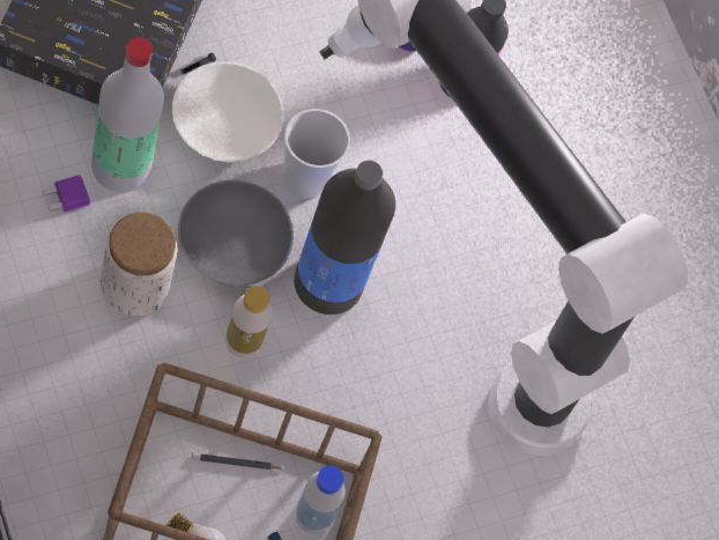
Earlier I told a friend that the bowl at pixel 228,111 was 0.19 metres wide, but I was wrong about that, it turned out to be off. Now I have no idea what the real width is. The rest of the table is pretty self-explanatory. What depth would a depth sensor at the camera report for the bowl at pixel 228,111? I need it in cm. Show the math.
Real size ~ 13.8 cm
Endpoints: (189, 73), (265, 149)
Apparent size = sqrt((265 - 189)**2 + (149 - 73)**2) = 107 px
Focal length ~ 2320 px
Depth = focal length * real size / apparent size = 2320 * 13.8 / 107 = 299.2 cm
